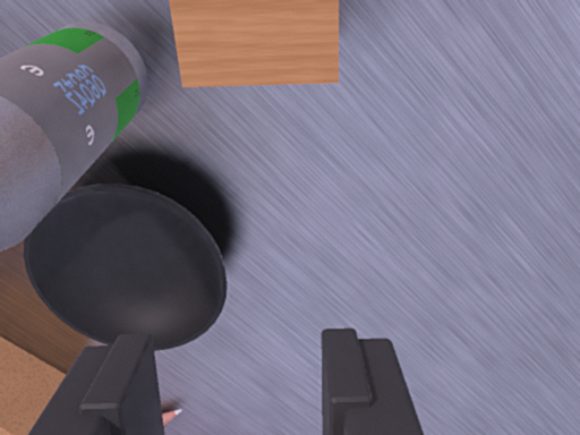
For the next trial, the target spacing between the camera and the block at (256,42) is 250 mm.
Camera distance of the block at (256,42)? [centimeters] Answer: 20
